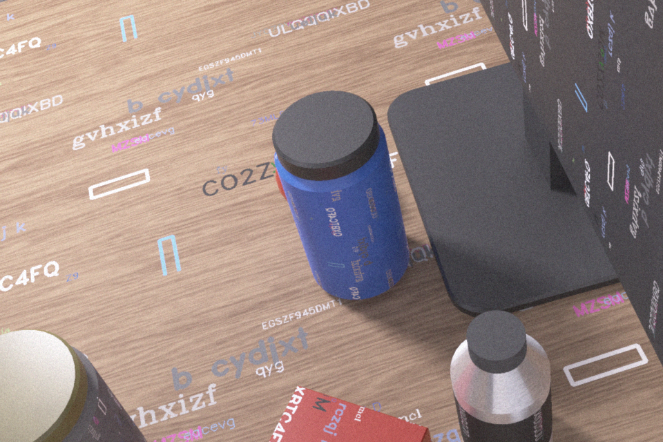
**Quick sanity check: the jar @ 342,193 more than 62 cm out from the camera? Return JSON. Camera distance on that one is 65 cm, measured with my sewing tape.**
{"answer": true}

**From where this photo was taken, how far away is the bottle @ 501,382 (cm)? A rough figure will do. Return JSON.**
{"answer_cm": 57}

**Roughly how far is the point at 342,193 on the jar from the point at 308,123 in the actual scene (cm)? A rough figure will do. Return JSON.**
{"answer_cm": 5}

